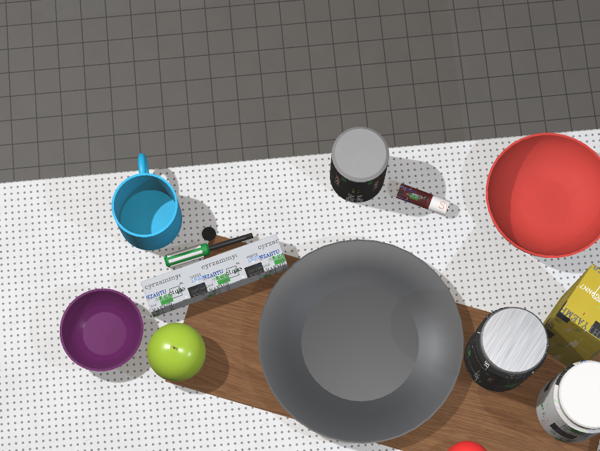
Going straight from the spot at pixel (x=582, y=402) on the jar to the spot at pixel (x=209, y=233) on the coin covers 0.54 m.
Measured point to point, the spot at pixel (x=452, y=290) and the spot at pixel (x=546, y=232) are 0.15 m apart.
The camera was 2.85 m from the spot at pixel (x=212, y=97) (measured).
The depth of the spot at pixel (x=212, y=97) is 2.85 m.
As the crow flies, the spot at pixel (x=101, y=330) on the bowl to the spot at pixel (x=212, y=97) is 1.06 m.
